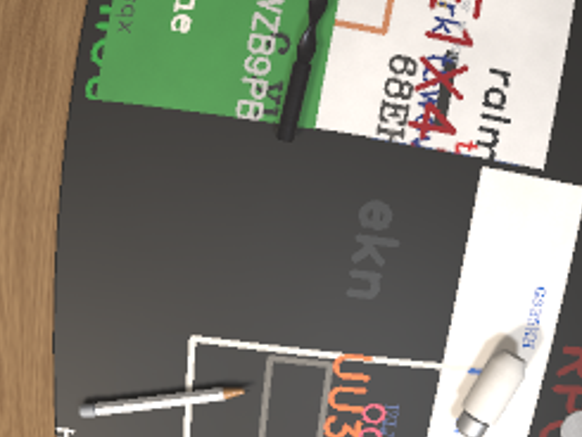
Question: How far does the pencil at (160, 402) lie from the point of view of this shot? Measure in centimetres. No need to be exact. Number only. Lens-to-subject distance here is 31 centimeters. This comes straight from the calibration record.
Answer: 31

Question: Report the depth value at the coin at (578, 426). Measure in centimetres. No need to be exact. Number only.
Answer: 32

